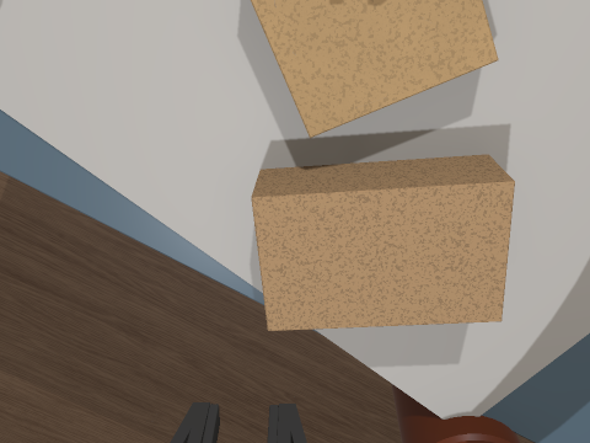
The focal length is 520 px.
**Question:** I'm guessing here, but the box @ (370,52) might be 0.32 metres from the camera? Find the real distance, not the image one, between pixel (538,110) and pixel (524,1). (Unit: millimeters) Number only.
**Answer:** 59

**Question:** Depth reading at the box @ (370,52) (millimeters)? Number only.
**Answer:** 263

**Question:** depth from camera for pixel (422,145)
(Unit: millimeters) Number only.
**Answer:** 308

